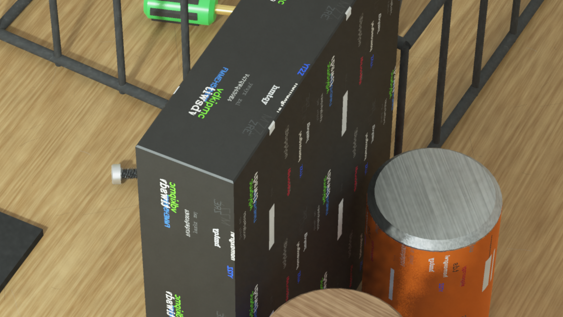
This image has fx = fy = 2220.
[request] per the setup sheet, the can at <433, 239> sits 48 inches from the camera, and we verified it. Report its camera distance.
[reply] 48 inches
